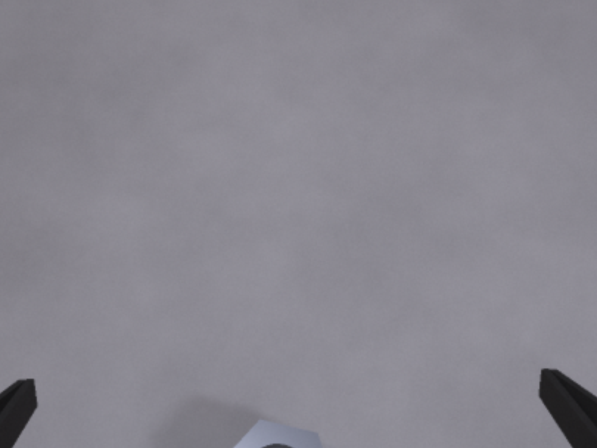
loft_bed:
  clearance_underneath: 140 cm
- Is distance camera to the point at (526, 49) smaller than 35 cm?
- Yes.
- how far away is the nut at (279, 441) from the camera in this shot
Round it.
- 22 cm.
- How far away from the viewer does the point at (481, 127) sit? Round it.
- 28 cm.
